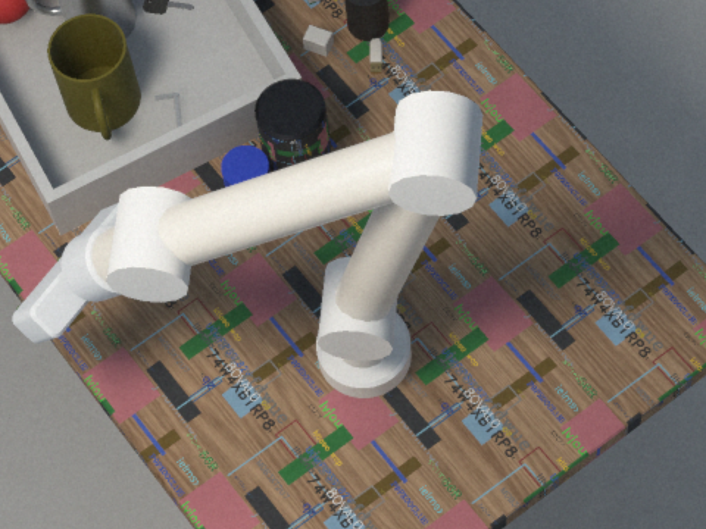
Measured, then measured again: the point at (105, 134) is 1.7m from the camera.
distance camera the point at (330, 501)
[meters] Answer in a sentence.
The depth is 1.6 metres.
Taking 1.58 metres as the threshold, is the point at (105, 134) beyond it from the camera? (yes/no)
yes
